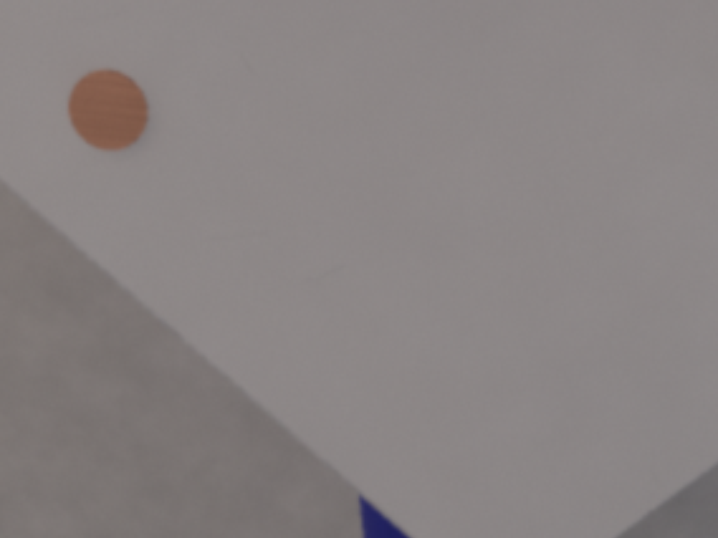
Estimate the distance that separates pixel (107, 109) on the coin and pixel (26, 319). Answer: 70.9 centimetres.
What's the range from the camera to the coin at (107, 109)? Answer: 30.1 centimetres.
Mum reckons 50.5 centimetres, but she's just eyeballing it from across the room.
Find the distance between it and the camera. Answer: 30.1 centimetres.
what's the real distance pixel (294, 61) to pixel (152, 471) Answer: 79.2 centimetres.
